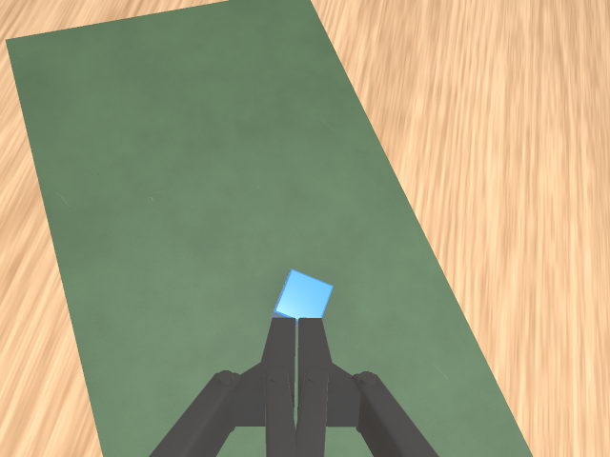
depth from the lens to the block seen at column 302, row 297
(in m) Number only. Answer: 0.248
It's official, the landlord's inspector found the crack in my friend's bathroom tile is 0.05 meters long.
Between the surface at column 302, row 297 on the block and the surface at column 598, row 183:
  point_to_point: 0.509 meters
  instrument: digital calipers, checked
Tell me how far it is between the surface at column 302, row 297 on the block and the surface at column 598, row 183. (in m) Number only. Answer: 0.509
